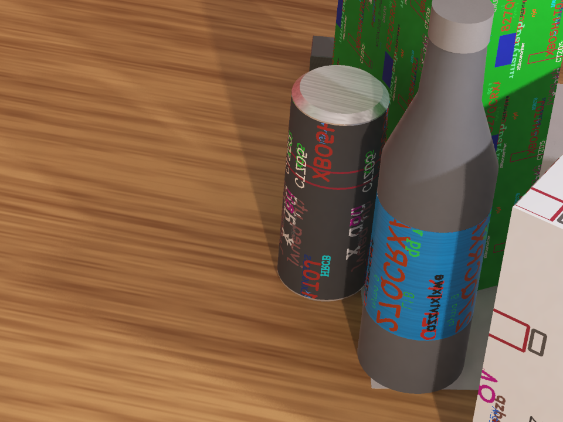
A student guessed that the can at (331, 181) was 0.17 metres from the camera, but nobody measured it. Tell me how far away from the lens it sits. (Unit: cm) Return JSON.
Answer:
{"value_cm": 97.3}
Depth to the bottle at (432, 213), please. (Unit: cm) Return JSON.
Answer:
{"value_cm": 90}
